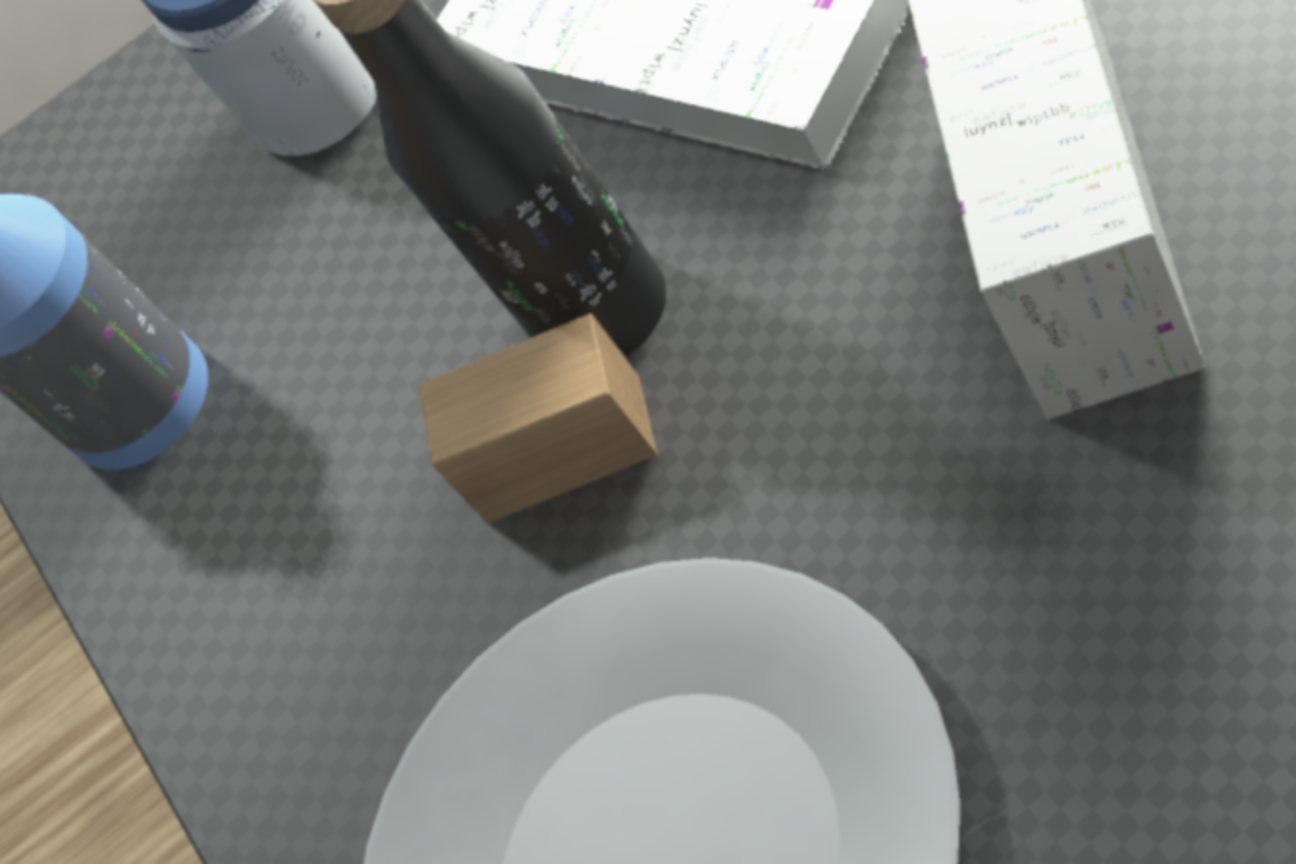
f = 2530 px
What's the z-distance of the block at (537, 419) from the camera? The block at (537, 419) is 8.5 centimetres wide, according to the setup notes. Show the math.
Physical size = 8.5 cm (as stated)
Edges: (433, 461), (638, 378)
Size in pixels = √((638 - 433)² + (461 - 378)²) = 221 px
Depth = focal length · physical size / size in pixels = 2530 · 8.5 / 221 = 97.3 cm
